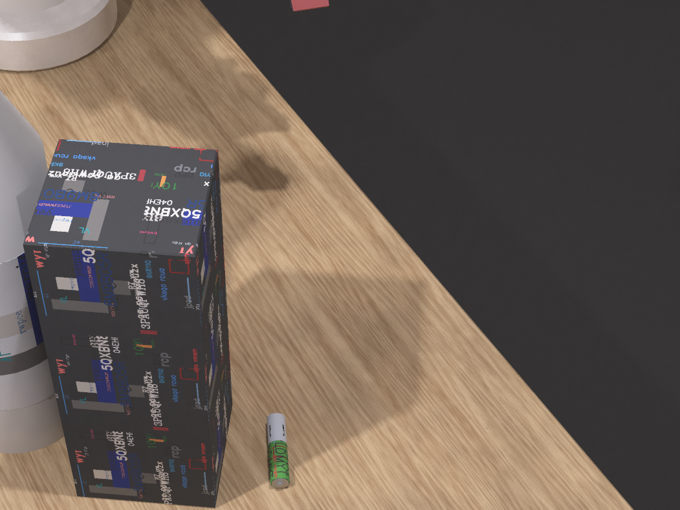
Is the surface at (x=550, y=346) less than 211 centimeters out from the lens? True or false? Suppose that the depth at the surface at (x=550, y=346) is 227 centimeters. false
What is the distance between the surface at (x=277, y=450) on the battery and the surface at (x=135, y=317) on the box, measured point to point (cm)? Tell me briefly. Straight line: 20 centimeters.
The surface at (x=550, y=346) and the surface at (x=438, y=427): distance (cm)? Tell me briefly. Straight line: 136 centimeters.
